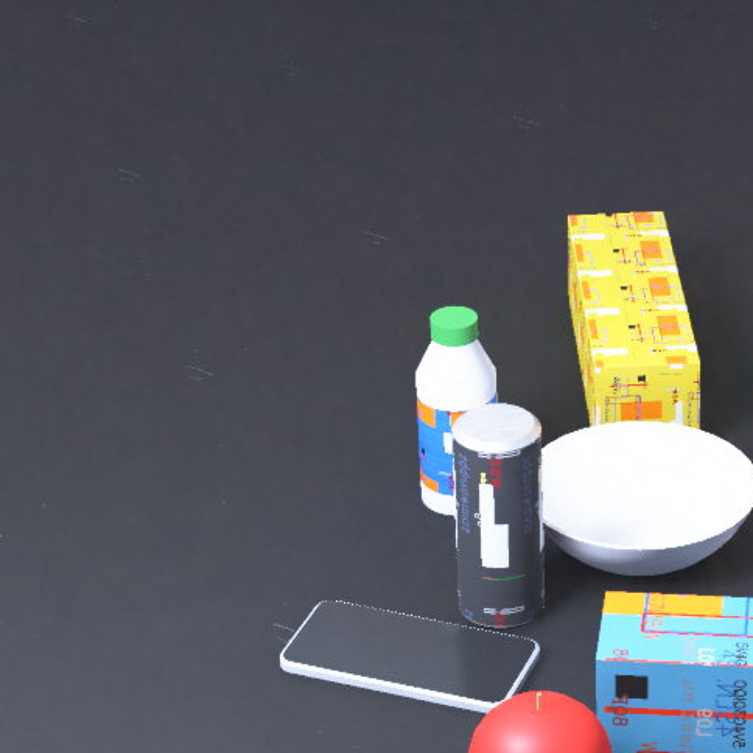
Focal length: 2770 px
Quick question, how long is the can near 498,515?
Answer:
0.14 meters
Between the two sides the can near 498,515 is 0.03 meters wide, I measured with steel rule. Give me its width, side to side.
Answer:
0.03 meters
